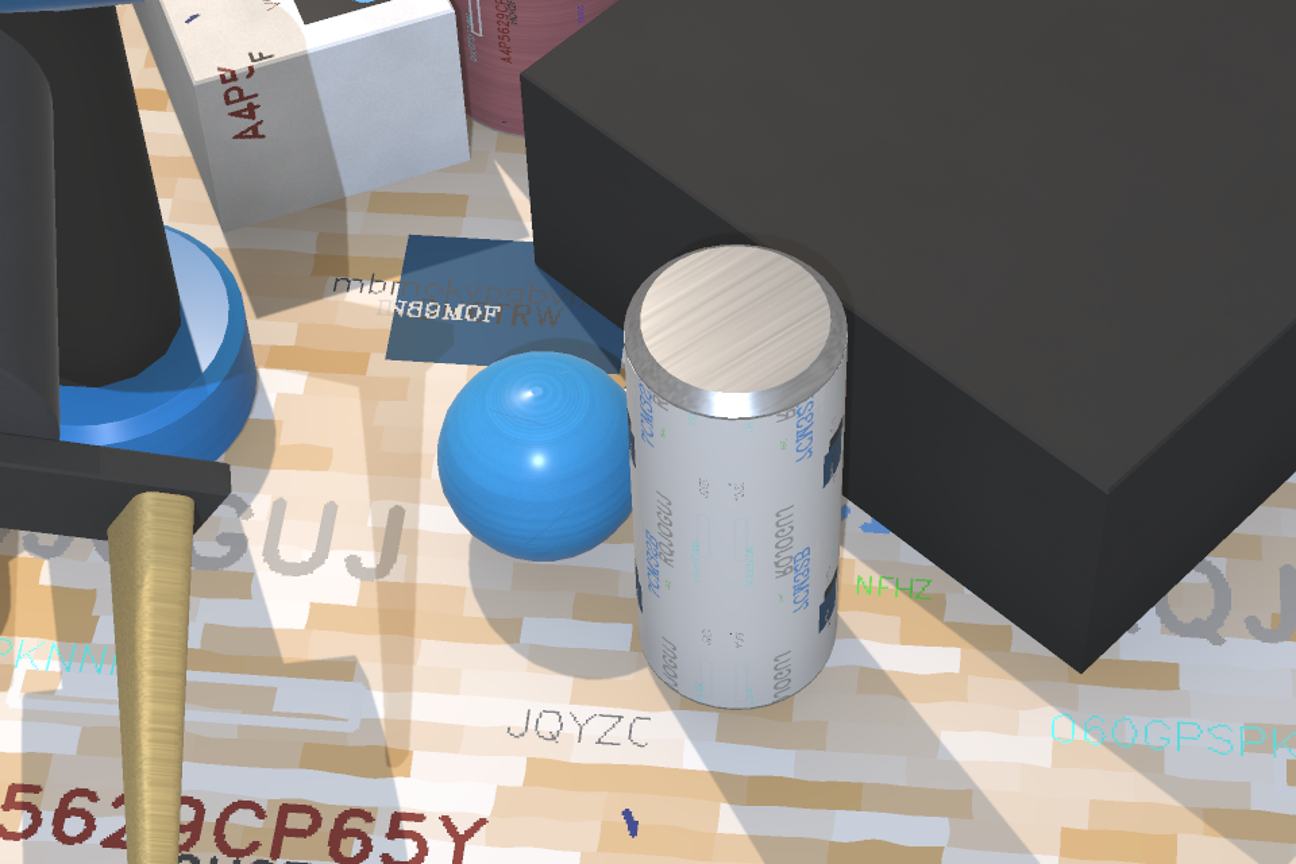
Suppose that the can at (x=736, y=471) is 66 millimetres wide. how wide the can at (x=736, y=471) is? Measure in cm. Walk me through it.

Physical size = 6.6 cm (from the question)
Answer: 6.6 cm
